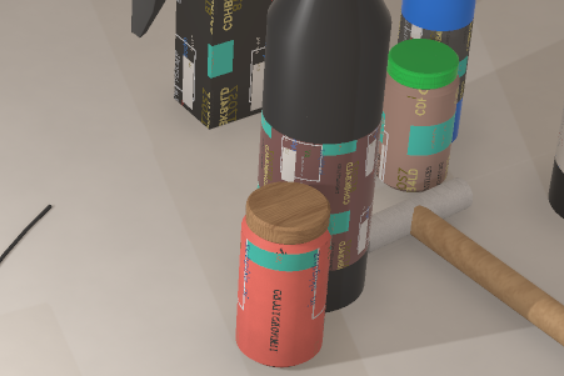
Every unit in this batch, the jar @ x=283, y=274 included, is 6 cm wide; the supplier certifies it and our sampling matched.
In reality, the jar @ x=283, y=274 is 6 cm wide.
